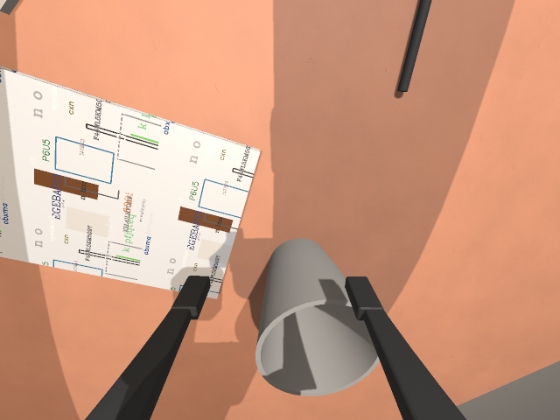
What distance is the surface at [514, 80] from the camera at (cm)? 18.4
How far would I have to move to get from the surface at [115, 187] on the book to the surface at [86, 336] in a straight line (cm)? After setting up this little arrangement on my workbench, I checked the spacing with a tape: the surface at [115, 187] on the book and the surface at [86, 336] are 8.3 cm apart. 8.3
